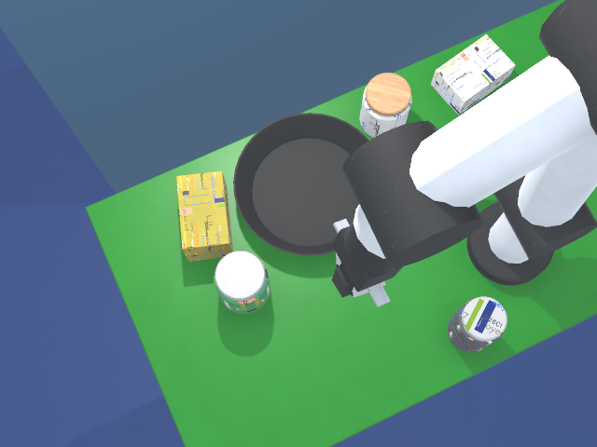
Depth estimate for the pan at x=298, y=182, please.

Approximately 49.9 inches.

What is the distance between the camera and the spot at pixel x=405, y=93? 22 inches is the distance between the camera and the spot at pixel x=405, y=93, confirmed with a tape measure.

22 inches.

